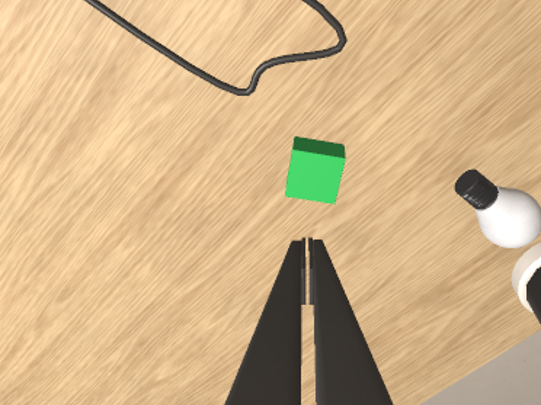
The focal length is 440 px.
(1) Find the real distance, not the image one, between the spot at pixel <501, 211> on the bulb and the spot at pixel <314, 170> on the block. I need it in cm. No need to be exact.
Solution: 16 cm.
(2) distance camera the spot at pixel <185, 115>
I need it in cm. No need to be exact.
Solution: 38 cm.
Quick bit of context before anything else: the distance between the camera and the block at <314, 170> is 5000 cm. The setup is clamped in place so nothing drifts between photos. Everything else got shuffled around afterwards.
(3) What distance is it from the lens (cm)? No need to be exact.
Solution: Roughly 36 cm. The 5000 cm figure must have the wrong number or unit.
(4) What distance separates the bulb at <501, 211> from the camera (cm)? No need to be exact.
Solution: 35 cm.
